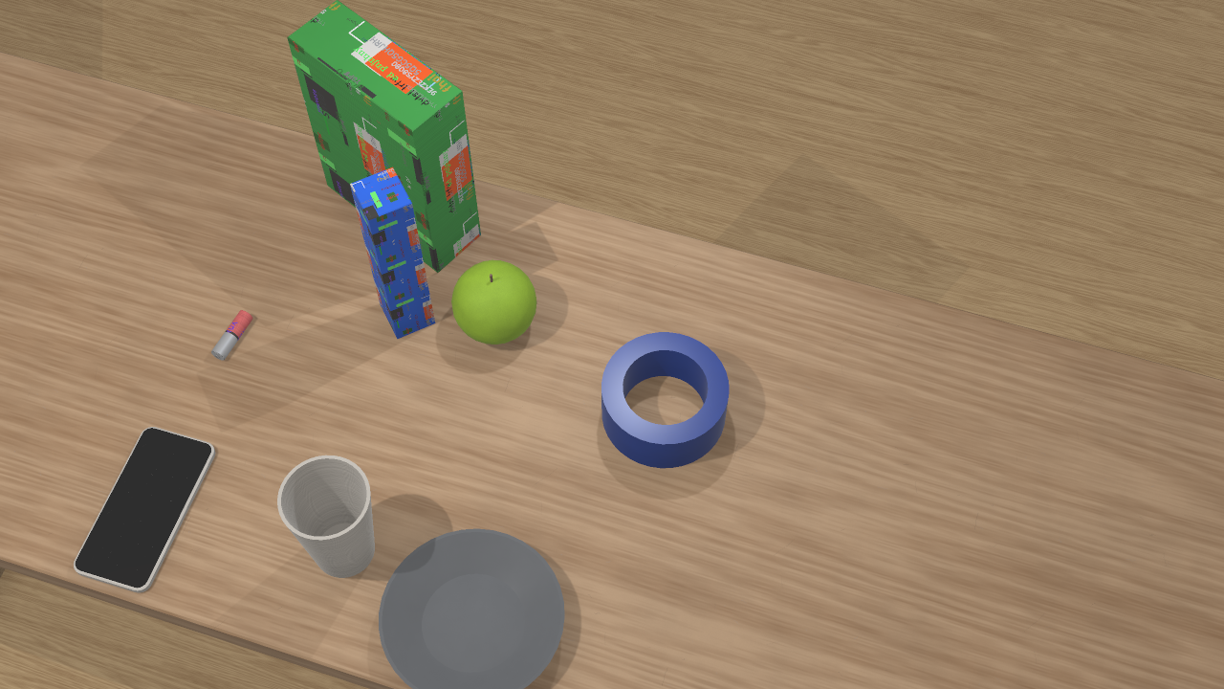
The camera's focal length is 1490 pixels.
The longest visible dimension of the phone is 15 cm.
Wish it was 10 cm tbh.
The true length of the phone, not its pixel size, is 15 cm.
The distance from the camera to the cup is 129 cm.
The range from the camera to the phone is 131 cm.
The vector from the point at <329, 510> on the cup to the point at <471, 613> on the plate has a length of 15 cm.
